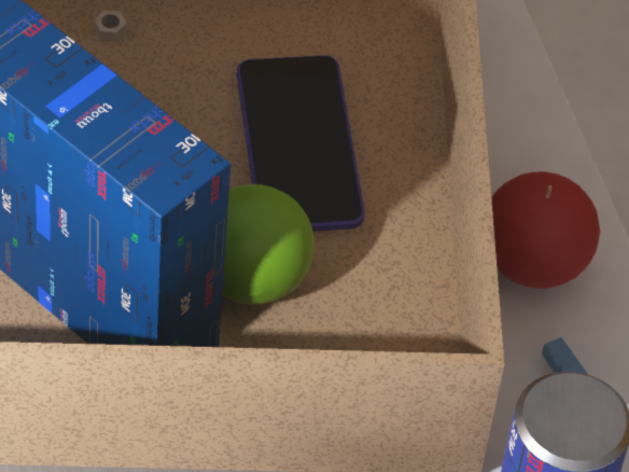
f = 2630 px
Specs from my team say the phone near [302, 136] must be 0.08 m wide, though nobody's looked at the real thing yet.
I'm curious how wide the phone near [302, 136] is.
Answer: 0.07 m.
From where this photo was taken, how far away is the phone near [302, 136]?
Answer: 1.74 m.
